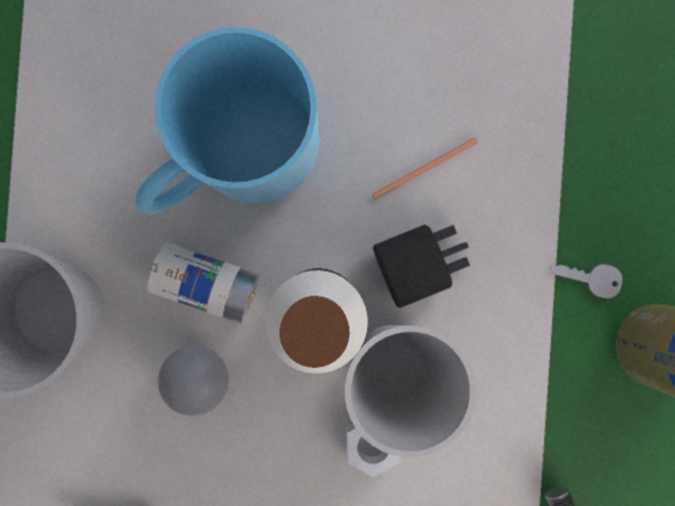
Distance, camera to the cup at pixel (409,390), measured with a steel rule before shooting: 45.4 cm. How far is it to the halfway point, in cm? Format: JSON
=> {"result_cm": 22.7}
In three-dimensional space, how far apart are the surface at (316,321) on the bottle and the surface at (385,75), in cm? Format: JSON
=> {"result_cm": 22}
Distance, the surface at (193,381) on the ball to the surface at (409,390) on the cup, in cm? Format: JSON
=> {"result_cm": 13.5}
